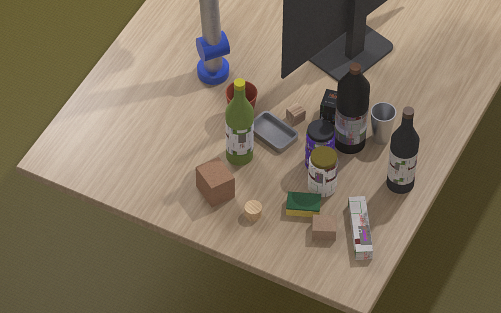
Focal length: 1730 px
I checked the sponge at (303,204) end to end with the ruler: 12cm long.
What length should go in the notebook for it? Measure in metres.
0.12 meters

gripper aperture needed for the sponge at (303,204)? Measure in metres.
0.09 meters

